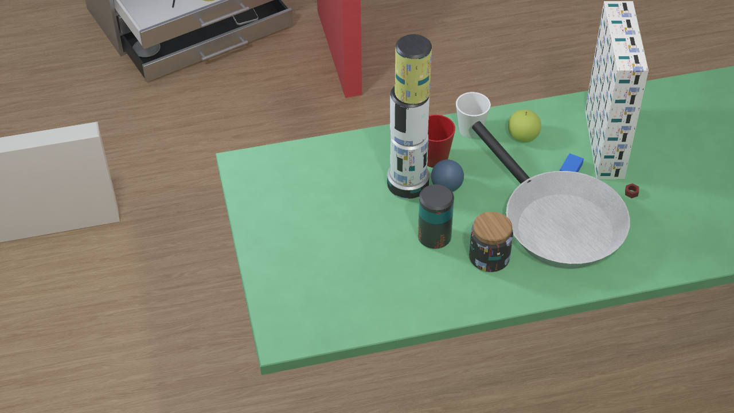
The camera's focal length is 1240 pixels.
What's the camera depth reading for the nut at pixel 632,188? 2.52 m
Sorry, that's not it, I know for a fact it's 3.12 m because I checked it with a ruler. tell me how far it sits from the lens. 3.12 m
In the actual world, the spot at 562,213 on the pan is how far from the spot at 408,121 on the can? 0.47 m
